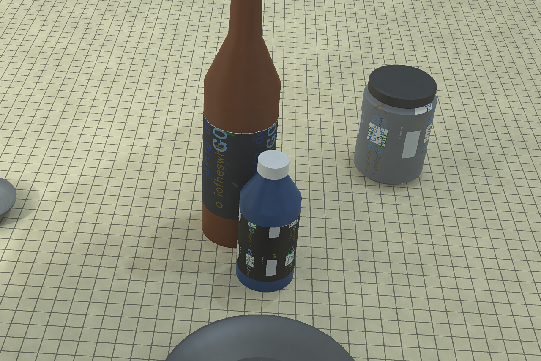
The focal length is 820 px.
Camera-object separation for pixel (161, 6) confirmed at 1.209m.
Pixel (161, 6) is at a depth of 1.209m.
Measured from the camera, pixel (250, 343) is 0.689m away.
